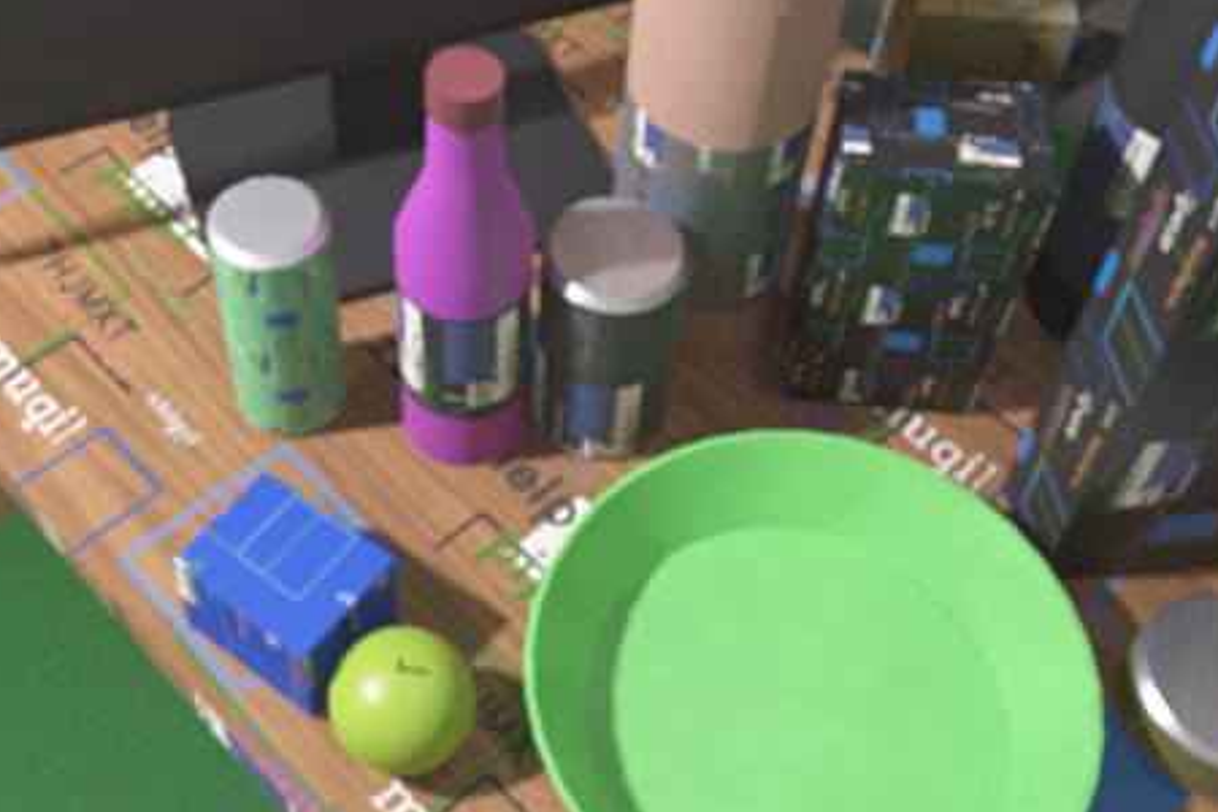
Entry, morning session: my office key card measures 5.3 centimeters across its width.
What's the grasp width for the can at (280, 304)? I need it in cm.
approximately 5.2 centimeters
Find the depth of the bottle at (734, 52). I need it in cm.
approximately 69.4 centimeters
